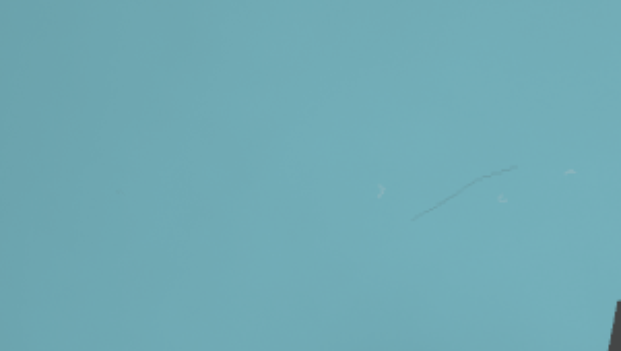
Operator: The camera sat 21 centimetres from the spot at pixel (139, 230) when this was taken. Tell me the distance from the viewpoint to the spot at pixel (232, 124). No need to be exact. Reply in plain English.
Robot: The spot at pixel (232, 124) is at a depth of 20 centimetres.
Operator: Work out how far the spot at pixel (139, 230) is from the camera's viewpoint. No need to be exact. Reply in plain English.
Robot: The distance between the lens and the spot at pixel (139, 230) is 21 centimetres.
